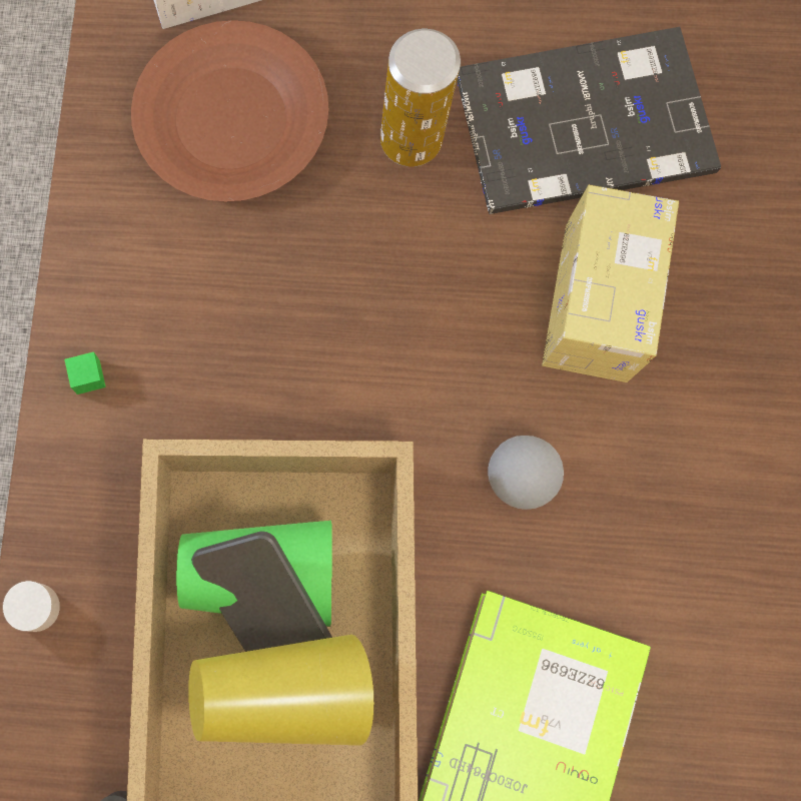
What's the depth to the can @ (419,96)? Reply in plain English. Close to 0.82 m.
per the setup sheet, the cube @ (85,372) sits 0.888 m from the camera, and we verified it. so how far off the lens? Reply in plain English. According to the information above, 0.888 m.
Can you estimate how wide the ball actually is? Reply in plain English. 0.054 m wide.
